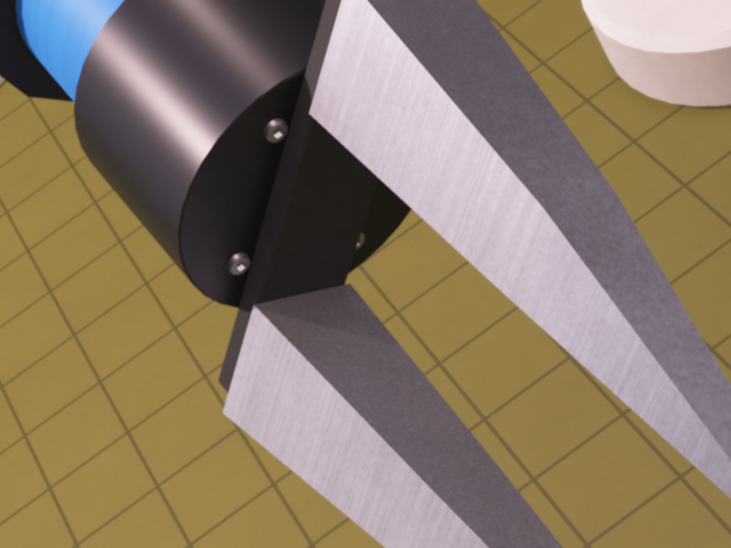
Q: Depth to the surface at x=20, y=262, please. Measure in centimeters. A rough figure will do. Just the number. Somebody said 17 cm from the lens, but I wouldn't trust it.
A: 86
